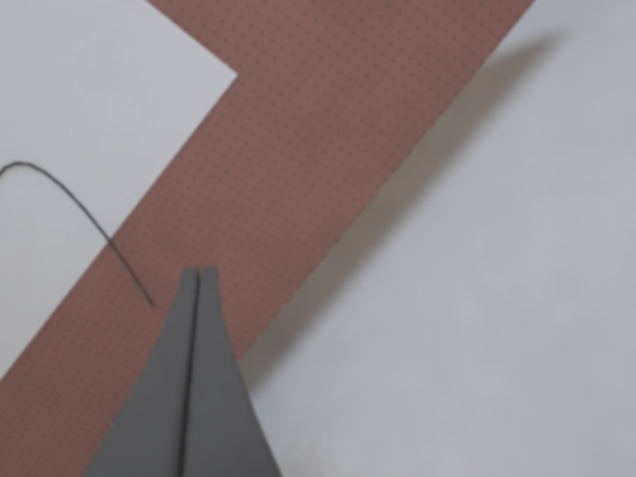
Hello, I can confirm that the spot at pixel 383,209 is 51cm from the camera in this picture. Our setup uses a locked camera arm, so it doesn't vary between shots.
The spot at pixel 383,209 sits 51cm from the camera.
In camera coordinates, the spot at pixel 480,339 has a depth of 34cm.
